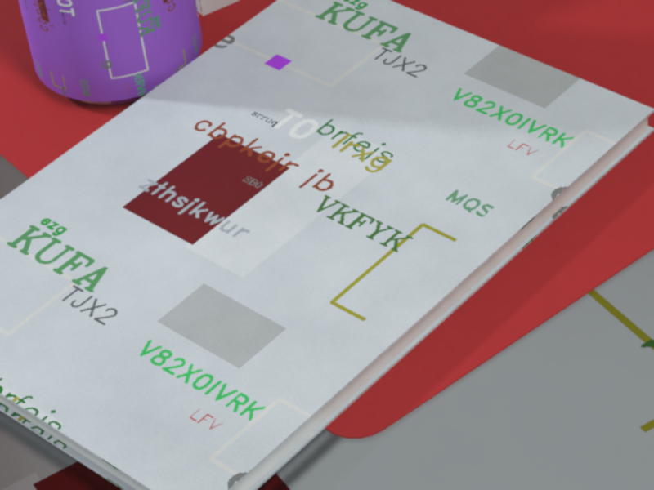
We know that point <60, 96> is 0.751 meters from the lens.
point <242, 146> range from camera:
0.702 meters
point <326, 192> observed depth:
0.678 meters
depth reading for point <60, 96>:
0.751 meters
